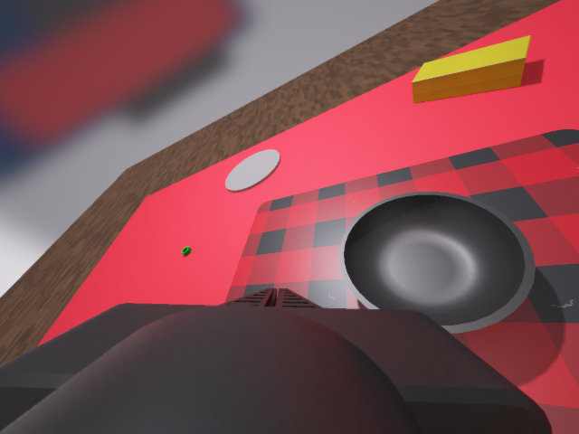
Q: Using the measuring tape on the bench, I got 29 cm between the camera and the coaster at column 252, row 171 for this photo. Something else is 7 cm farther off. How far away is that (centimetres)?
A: 36 cm.
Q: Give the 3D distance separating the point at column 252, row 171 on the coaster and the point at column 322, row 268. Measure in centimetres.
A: Approx. 18.5 cm.
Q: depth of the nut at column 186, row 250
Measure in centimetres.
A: Approx. 22.8 cm.
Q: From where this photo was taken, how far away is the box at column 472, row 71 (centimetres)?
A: Approx. 19.4 cm.
